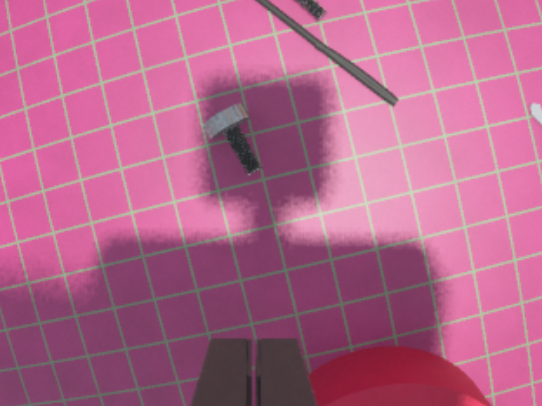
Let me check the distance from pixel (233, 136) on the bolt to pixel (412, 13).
Estimated: 0.097 metres.
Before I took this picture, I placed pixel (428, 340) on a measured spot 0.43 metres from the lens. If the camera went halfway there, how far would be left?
Going by the figure you gave, it's 0.215 metres.
